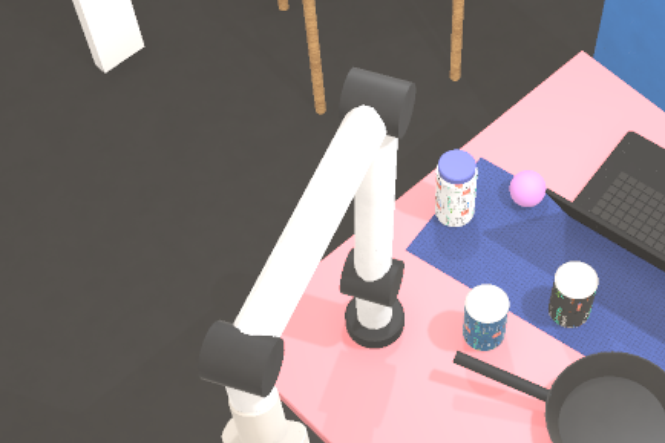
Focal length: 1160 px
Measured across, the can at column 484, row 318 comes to 7 centimeters.
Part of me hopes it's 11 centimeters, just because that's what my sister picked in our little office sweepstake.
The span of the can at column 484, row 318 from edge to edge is 7 centimeters.
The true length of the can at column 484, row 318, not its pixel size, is 12 centimeters.
